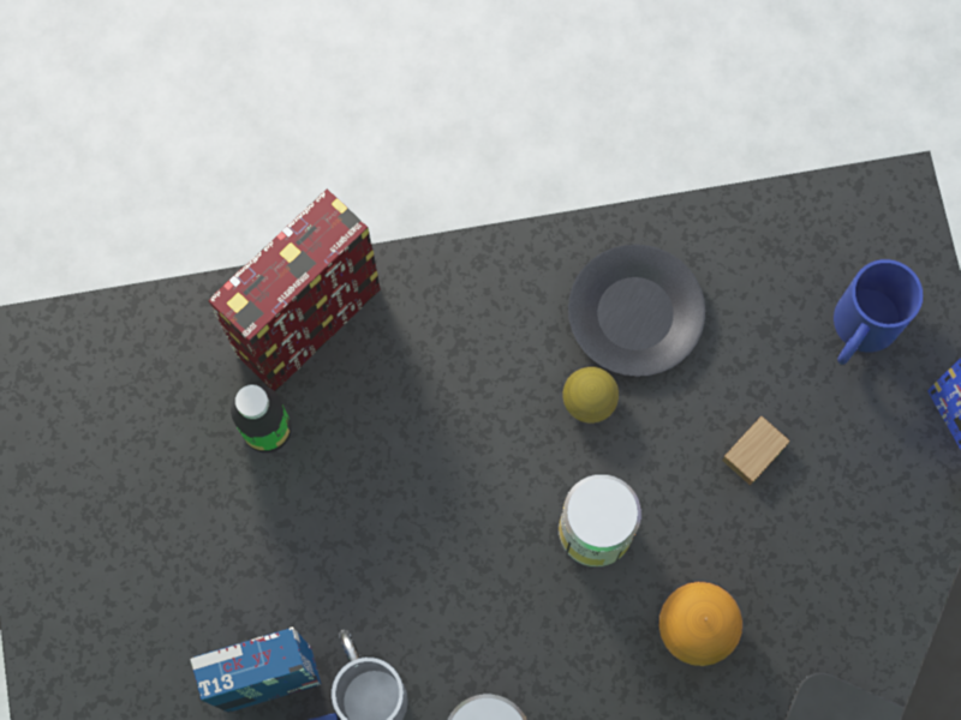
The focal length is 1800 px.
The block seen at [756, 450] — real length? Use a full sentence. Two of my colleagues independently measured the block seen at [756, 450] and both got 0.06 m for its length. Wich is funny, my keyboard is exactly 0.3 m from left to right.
The overall length of the block seen at [756, 450] works out to 0.06 m.
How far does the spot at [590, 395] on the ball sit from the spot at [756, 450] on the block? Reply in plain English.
Straight-line distance, the spot at [756, 450] on the block to the spot at [590, 395] on the ball: 0.18 m.
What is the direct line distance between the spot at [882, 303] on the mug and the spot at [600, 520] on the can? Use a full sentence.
Measured in 3D, the distance from the spot at [882, 303] on the mug to the spot at [600, 520] on the can is 0.4 m.
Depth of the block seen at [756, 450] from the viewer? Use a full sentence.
The depth at the block seen at [756, 450] is 1.8 m.
